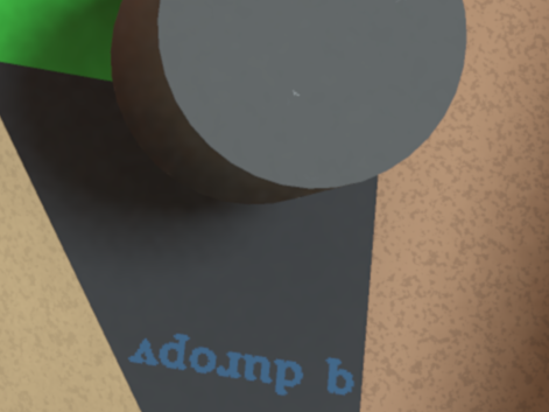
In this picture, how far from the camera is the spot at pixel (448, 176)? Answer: 0.523 m, roughly.
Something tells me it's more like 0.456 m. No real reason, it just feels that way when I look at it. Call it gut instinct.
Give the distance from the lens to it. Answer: 0.523 m from the camera.
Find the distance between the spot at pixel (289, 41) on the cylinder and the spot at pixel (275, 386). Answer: 0.085 m
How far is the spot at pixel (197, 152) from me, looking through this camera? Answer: 0.429 m from the camera.
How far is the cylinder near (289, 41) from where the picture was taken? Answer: I'd estimate 0.422 m.
